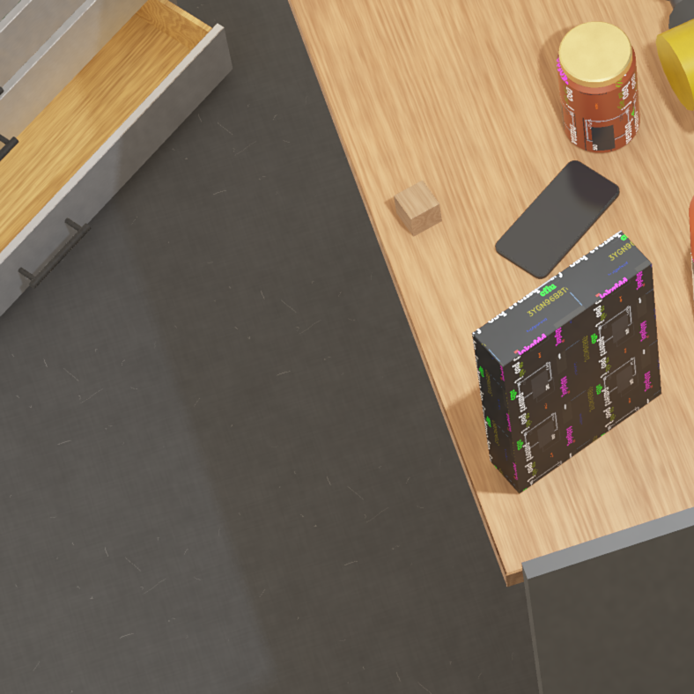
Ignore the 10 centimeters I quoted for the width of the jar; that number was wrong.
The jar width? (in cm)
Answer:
9
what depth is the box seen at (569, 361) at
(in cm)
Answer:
478
